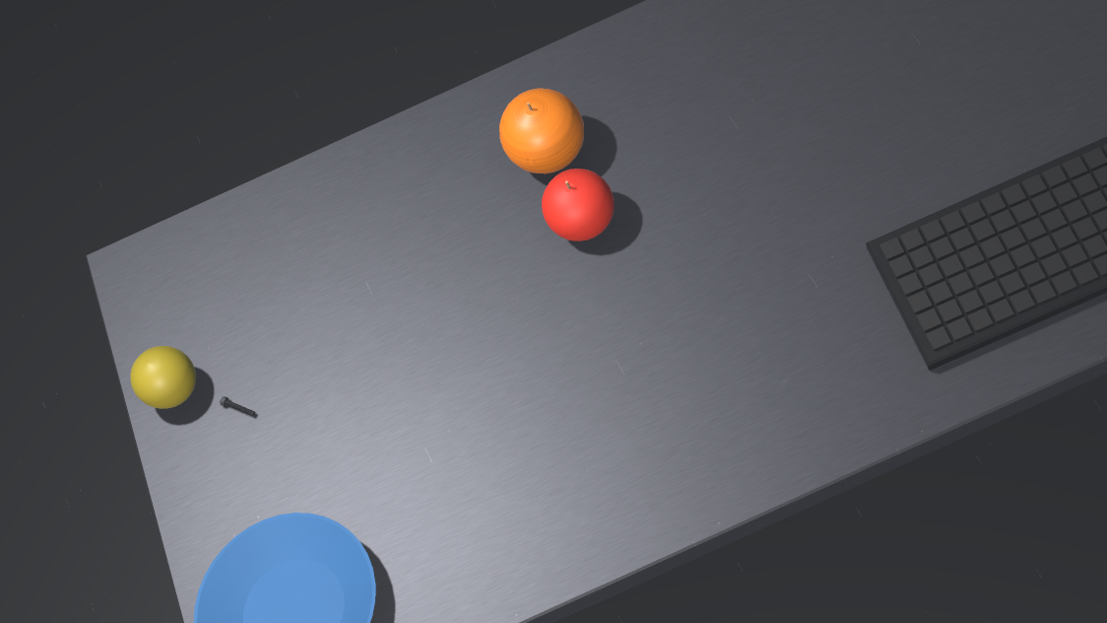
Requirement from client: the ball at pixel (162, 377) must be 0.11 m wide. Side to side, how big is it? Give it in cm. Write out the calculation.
Depth ≈ 153.1 cm
Endpoints: (130, 377), (195, 377)
Apparent span = 195 − 130 = 65 px
Focal length ≈ 1720 px
Physical span = depth × apparent span / focal length = 153.1 × 65 / 1720 = 5.8 cm
